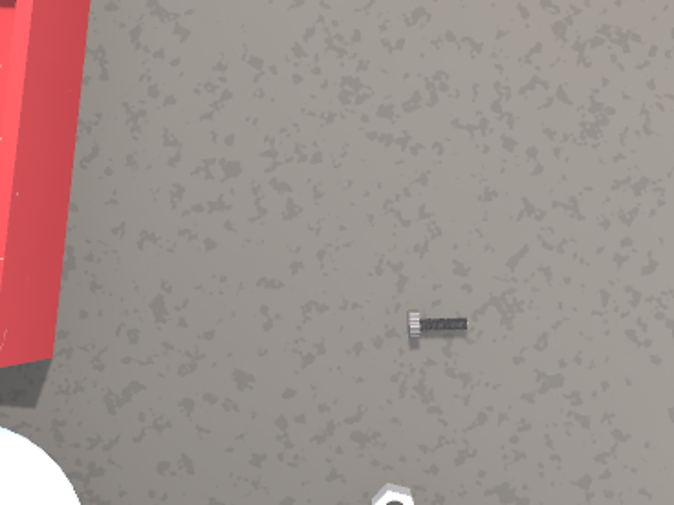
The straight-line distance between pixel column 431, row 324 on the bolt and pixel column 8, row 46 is 8.3 in.
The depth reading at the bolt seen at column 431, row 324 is 7.4 in.
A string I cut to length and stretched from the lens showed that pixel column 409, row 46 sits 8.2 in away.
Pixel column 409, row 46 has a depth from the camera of 8.2 in.
